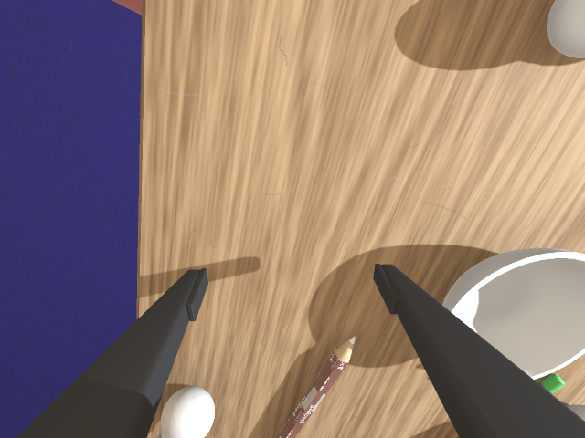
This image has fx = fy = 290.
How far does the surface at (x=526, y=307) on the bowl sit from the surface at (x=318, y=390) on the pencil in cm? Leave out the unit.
12.5

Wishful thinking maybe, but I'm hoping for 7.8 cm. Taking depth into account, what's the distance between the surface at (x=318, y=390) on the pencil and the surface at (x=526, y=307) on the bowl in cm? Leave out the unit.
12.5

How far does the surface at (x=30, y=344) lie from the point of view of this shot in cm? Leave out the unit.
139.2

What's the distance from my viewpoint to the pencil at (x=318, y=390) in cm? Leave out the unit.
17.3

